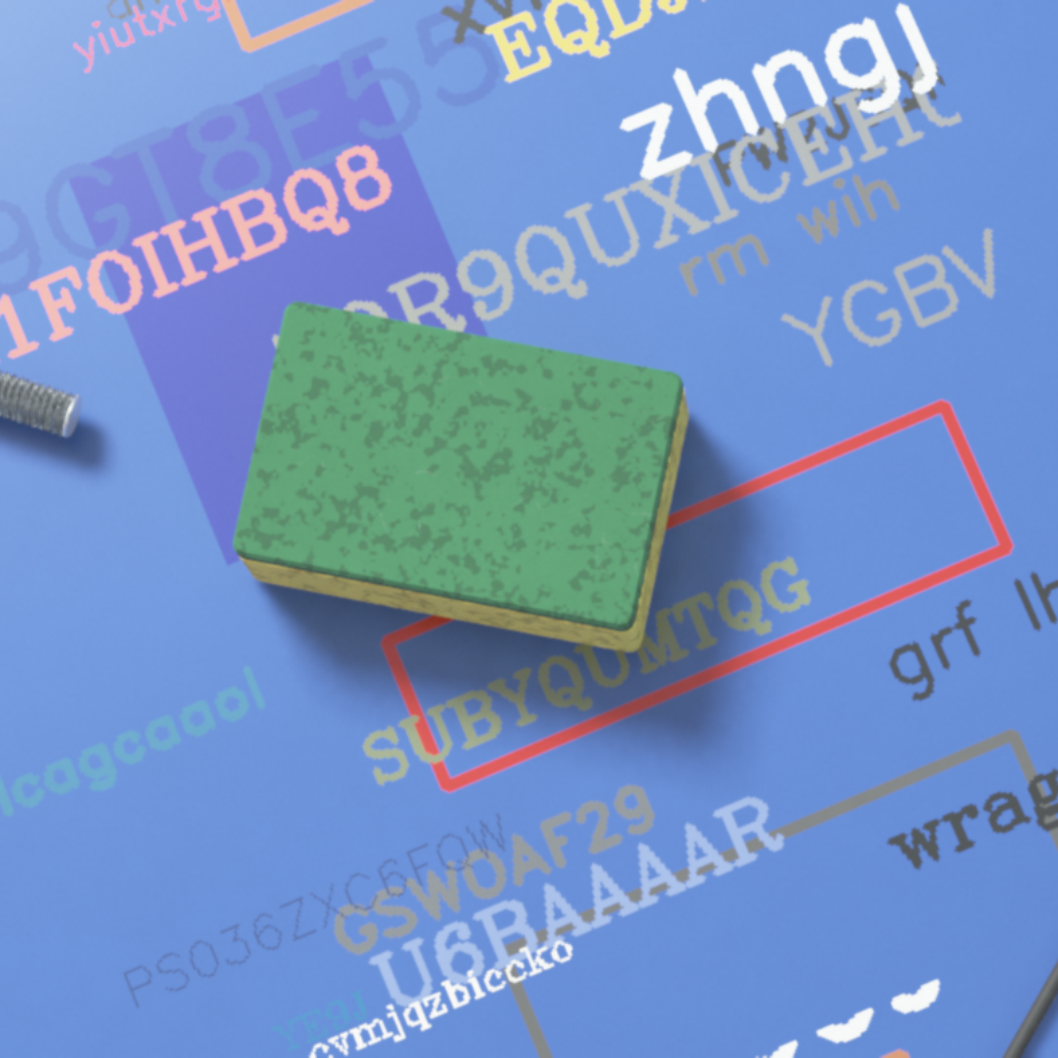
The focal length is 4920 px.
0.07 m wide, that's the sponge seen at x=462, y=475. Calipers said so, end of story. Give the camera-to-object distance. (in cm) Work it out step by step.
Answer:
True span = 7.0 cm, as given
Endpoints: (434, 613), (487, 338)
Span in pixels = √((487 - 434)² + (613 - 338)²) = 280 px
Depth = focal length · true span / span in pixels = 4920 · 7.0 / 280 = 123.0 cm
